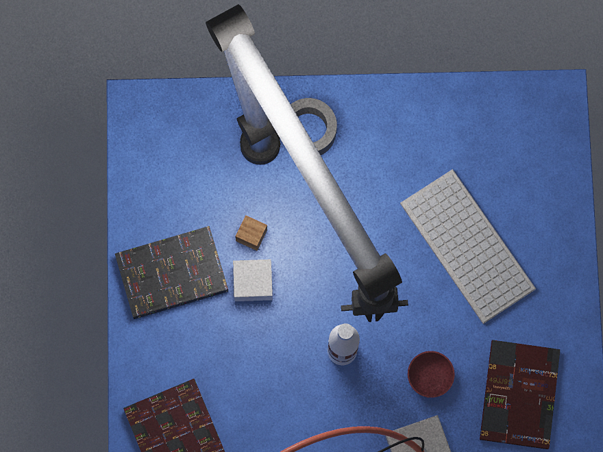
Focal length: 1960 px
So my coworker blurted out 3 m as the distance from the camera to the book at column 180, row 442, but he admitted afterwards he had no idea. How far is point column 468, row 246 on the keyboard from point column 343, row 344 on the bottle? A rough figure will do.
About 0.4 m.
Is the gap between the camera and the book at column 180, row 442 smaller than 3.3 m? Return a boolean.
False
